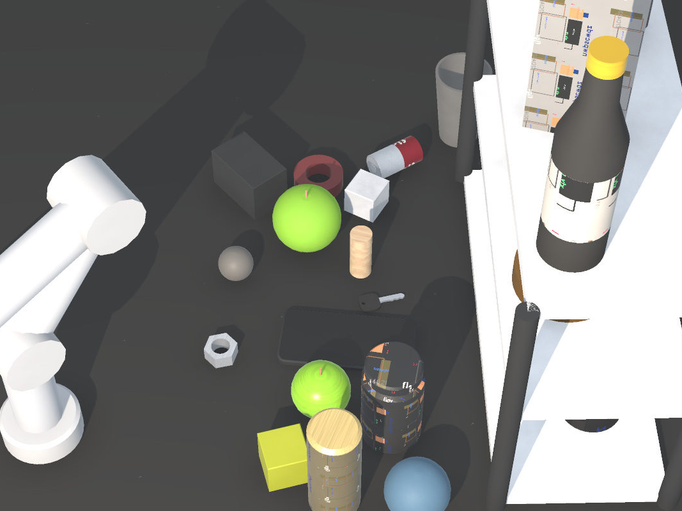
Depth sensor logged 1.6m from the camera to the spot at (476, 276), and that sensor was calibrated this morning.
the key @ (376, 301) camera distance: 1.588m.
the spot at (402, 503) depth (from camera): 1.379m.
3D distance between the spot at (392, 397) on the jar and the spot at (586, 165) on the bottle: 0.372m.
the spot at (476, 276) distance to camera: 1.6m.
